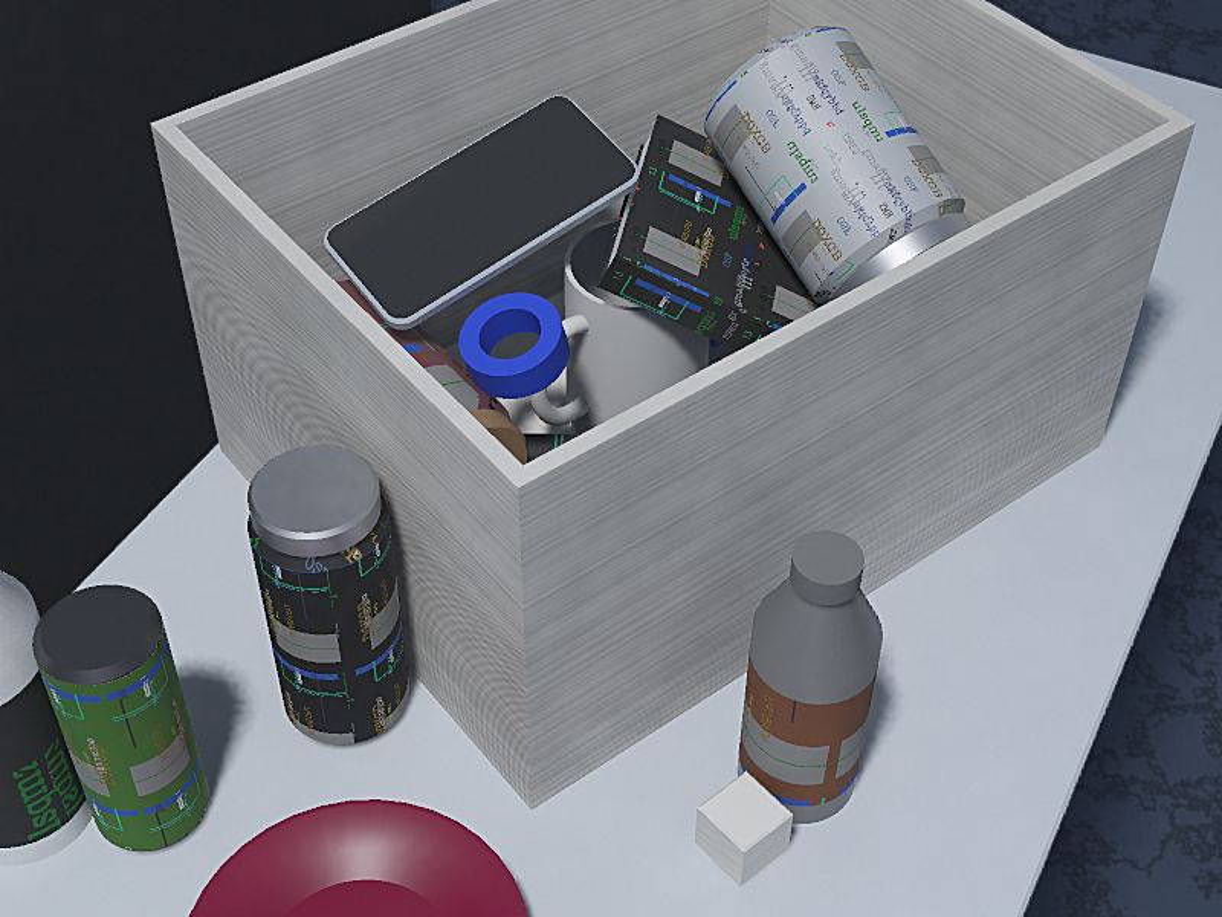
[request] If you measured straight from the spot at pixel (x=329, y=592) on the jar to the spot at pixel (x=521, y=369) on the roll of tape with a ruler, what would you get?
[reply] 15.8 cm.
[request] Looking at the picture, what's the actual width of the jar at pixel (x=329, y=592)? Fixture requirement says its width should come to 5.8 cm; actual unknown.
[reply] 5.9 cm.
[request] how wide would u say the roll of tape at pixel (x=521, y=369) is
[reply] 5 cm.
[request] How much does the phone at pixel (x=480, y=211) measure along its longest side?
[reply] 15.6 cm.
